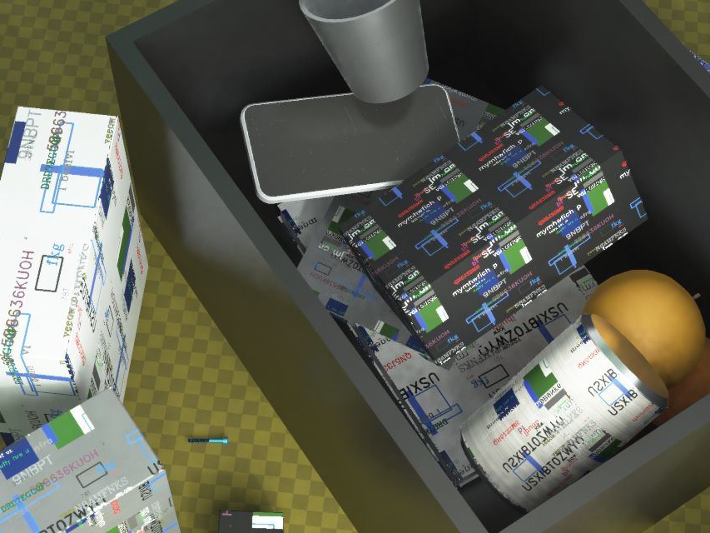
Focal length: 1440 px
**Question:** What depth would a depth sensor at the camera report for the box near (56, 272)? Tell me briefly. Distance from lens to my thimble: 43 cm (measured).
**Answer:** Approximately 83.7 cm.

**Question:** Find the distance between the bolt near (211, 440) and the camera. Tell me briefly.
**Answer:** Somewhere near 99.9 cm.

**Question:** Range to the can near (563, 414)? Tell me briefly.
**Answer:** The camera is 83.7 cm from the can near (563, 414).

